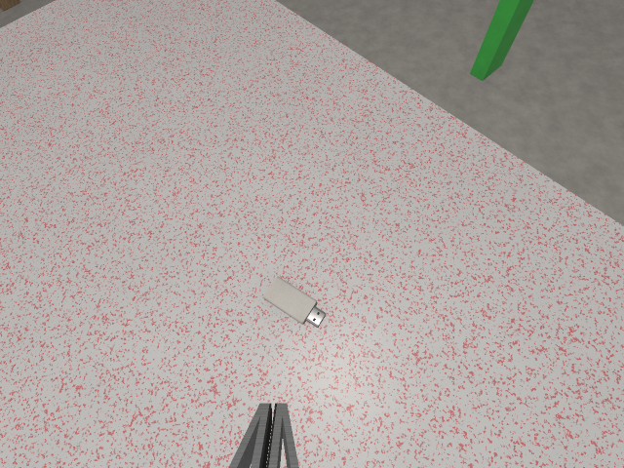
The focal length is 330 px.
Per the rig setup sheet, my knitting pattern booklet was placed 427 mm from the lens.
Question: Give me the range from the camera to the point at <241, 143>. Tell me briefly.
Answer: Around 220 mm.

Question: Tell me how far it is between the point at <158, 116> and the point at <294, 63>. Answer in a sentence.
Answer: It comes to 106 mm.

